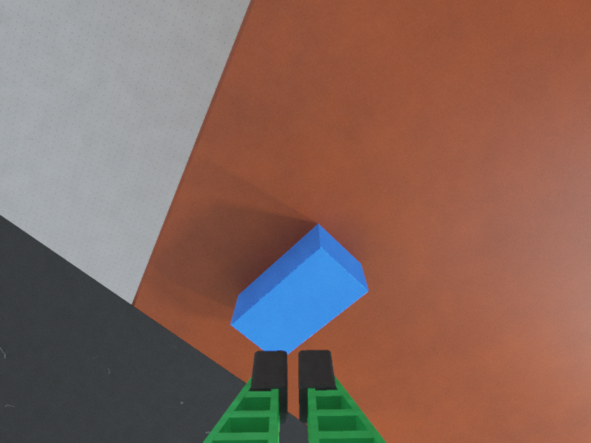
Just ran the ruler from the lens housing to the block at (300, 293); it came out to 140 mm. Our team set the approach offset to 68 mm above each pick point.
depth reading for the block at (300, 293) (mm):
140
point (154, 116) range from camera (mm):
900
